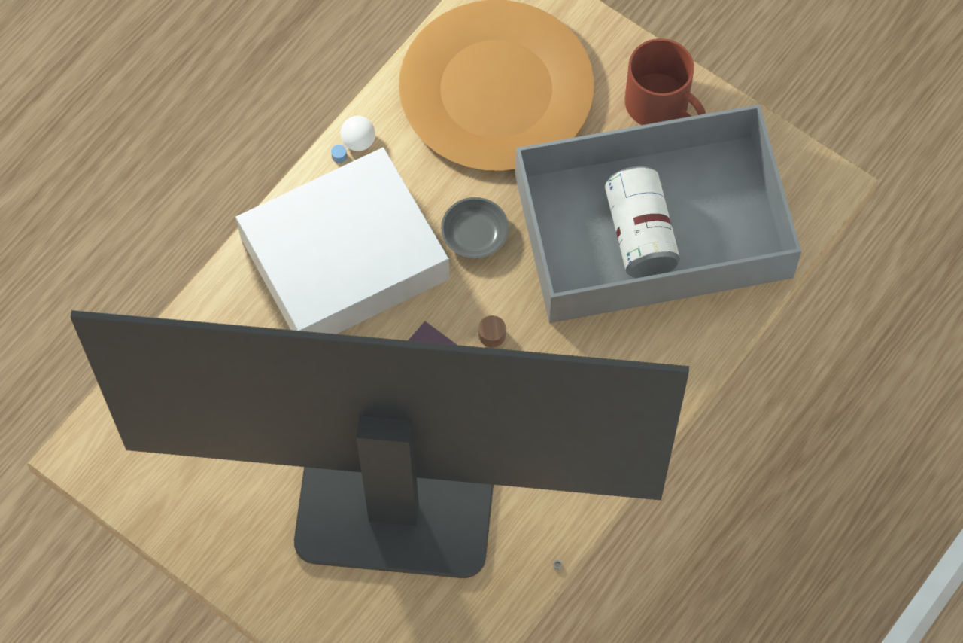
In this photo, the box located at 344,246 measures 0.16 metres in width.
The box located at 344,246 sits 2.1 metres from the camera.
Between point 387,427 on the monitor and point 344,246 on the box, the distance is 0.31 metres.
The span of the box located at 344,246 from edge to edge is 0.16 metres.
